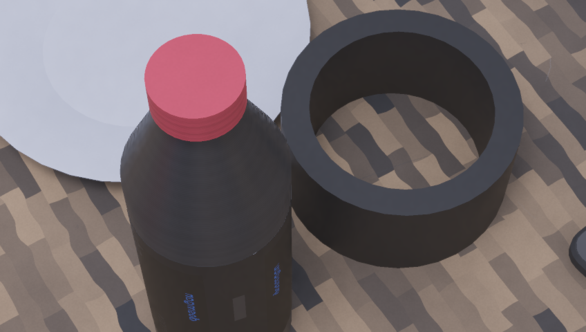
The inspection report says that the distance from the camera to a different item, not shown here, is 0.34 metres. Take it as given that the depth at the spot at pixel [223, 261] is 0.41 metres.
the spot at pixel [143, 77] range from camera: 0.564 metres
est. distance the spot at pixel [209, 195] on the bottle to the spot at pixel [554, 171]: 0.207 metres
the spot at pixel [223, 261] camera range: 0.41 metres
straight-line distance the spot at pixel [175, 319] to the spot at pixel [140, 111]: 0.126 metres
